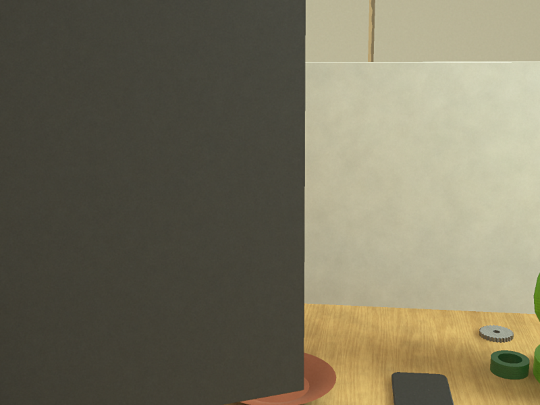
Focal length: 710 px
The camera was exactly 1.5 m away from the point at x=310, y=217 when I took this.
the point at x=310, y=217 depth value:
1.5 m
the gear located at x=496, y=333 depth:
1.094 m
